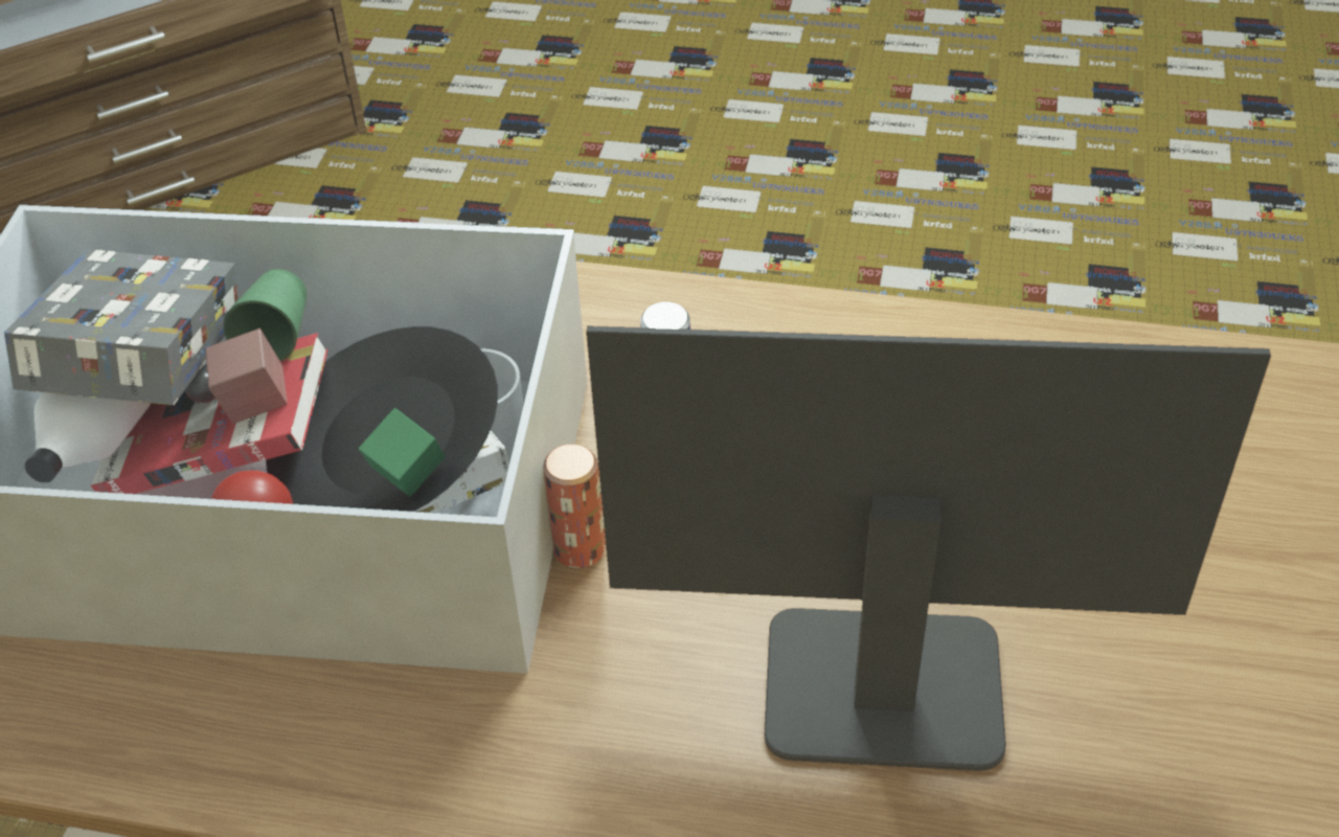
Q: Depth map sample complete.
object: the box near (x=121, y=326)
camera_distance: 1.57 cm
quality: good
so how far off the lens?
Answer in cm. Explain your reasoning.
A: 1.57 cm can't be right, so I'll go by the picture.
True size: about 19.2 cm
Edge pixels: (20, 316), (222, 335)
Size in pixels = sqrt((222 - 20)^2 + (335 - 316)^2) = 203 px
Focal length: about 1590 px
Depth = focal length * true size / size in pixels = 1590 * 19.2 / 203 = 150.4 cm
